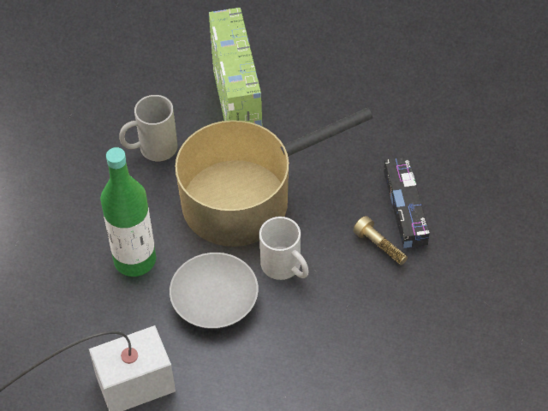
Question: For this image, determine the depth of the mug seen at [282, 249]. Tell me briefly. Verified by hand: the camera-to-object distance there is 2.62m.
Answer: Depth: 2.62m.

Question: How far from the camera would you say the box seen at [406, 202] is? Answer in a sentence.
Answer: The depth is 2.76m.

